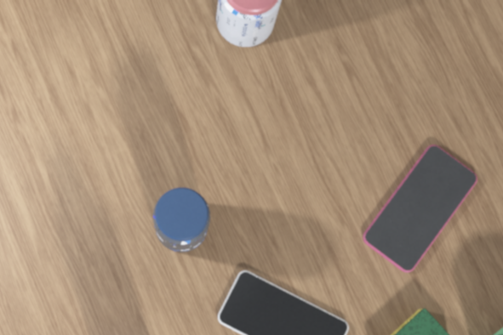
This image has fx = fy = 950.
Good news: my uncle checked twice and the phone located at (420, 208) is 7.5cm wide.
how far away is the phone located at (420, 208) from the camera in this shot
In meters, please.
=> 1.19 m
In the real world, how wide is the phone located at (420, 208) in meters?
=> 0.075 m
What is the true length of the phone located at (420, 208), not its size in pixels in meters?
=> 0.156 m
